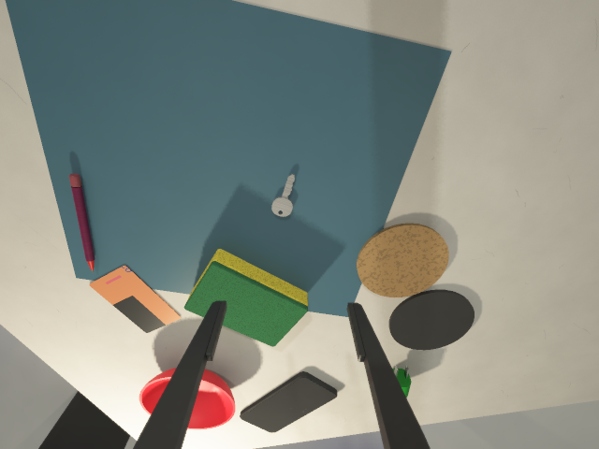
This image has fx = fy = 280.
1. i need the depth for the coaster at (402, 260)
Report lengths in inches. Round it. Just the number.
11
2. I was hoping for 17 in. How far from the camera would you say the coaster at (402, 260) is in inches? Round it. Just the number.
11
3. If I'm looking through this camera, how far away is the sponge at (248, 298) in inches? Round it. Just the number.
11
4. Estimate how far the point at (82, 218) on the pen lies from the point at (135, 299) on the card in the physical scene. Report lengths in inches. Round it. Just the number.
4
